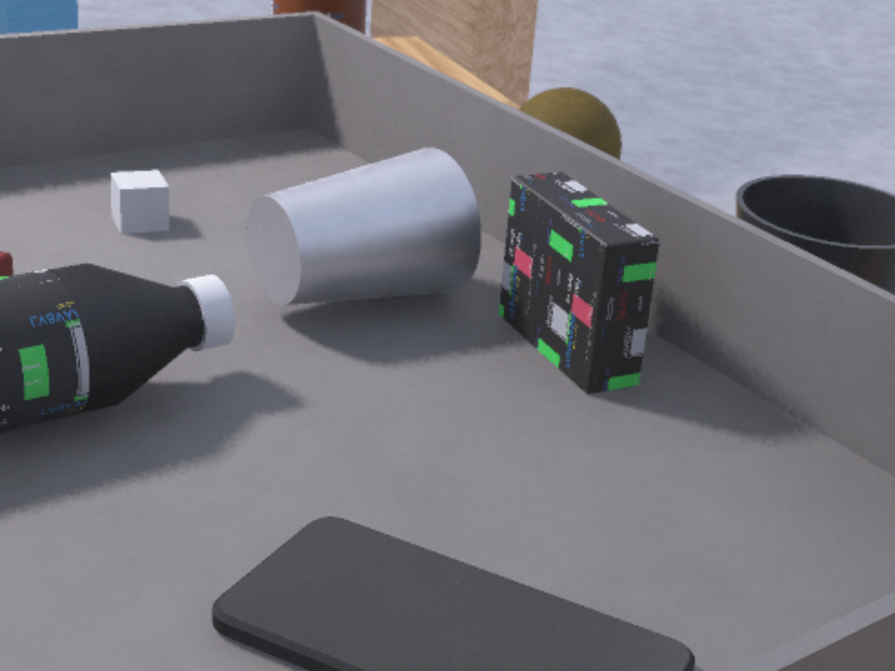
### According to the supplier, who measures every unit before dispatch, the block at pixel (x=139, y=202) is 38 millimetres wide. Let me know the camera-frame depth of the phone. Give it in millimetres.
653 millimetres

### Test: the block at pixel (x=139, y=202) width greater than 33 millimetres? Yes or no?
Yes

